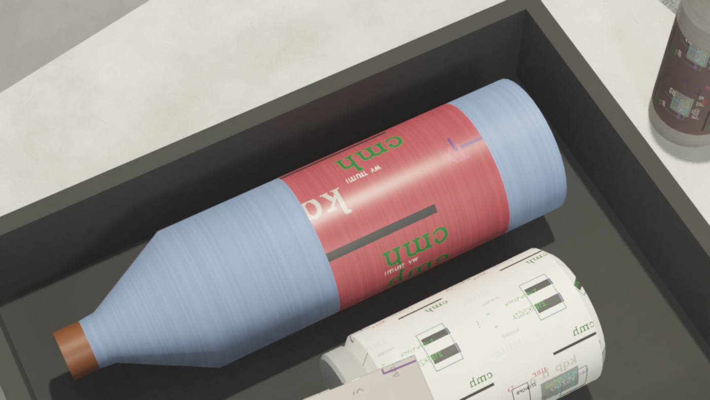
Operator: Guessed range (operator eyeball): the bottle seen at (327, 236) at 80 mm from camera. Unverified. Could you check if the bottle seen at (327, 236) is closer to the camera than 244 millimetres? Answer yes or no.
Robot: No.
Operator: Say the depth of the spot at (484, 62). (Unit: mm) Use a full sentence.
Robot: The distance from the camera to the spot at (484, 62) is 911 millimetres.
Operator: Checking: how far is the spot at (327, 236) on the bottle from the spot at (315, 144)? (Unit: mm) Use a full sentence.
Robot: The distance from the spot at (327, 236) on the bottle to the spot at (315, 144) is 118 millimetres.
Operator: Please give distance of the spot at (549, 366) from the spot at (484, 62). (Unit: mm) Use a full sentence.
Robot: Measured in 3D, the distance from the spot at (549, 366) to the spot at (484, 62) is 237 millimetres.
